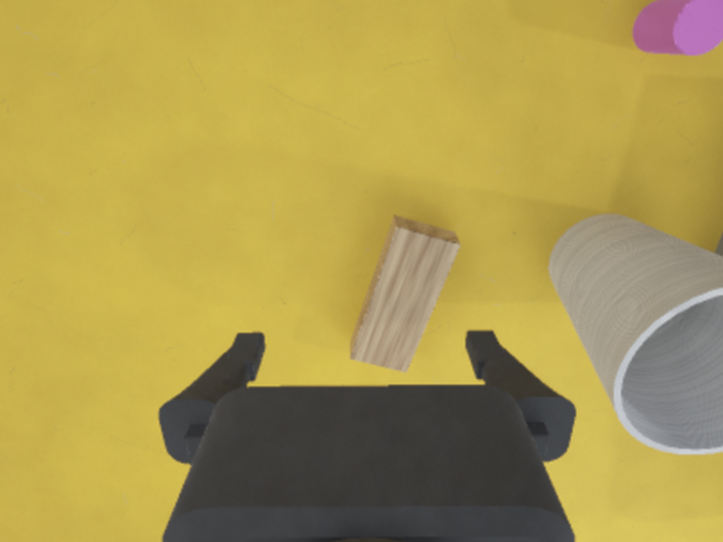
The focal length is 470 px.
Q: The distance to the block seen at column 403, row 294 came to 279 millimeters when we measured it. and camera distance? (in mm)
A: 279 millimeters
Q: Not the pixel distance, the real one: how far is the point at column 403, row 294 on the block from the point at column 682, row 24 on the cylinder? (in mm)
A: 184 millimeters
